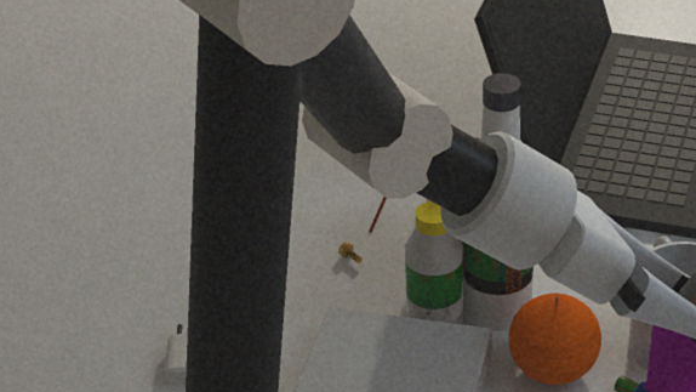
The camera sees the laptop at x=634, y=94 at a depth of 168.6 centimetres.
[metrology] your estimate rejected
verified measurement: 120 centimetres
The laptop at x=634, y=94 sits 120 centimetres from the camera.
